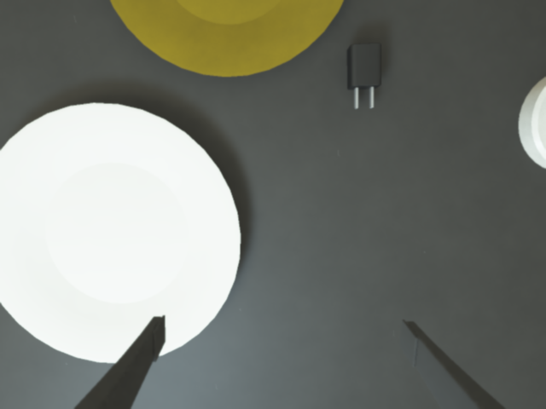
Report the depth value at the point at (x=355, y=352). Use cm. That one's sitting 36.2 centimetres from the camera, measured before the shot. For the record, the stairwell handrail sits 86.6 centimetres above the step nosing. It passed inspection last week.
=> 36.2 cm
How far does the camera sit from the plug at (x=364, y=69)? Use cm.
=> 30.4 cm
